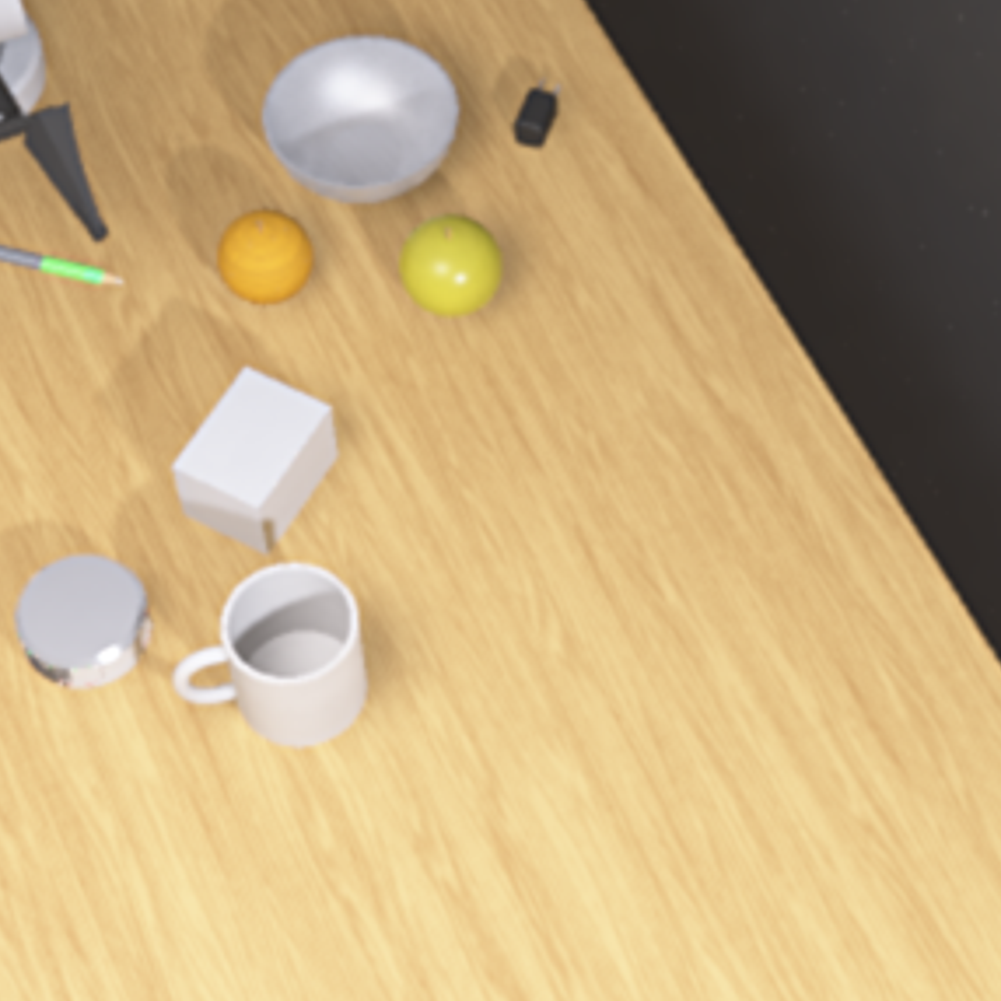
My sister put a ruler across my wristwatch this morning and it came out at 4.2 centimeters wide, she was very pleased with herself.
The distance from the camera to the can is 190 centimeters.
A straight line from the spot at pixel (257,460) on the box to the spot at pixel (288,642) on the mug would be 12 centimeters long.
